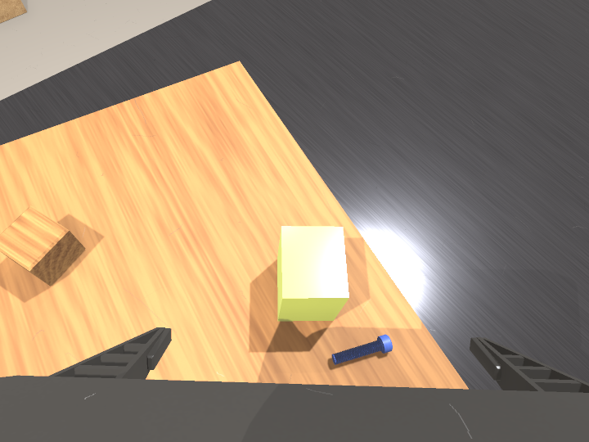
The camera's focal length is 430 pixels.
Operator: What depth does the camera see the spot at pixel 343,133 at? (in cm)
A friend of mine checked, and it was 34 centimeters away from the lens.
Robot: 34 centimeters.
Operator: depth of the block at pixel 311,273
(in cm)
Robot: Approximately 23.1 centimeters.
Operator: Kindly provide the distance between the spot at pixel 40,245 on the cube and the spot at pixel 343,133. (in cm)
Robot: Approximately 22.3 centimeters.
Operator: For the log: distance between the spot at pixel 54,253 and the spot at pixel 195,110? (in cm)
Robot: Approximately 15 centimeters.
